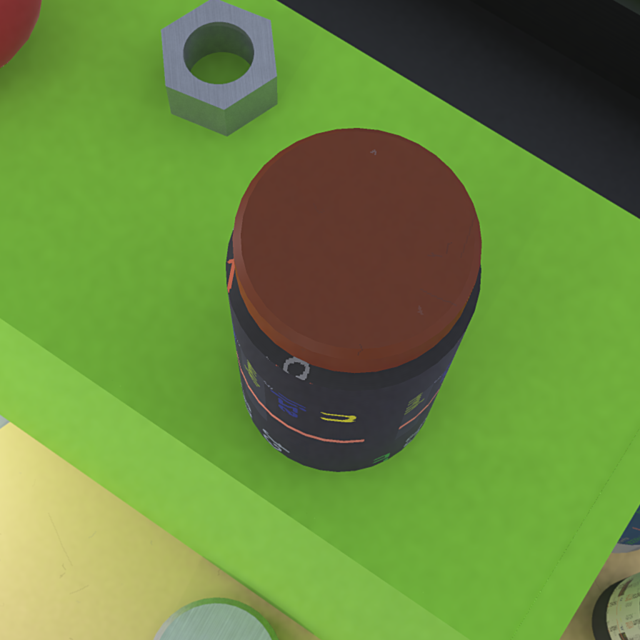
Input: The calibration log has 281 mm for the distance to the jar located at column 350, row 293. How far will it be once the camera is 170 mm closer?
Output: 111 mm
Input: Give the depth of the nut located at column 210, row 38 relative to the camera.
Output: 435 mm
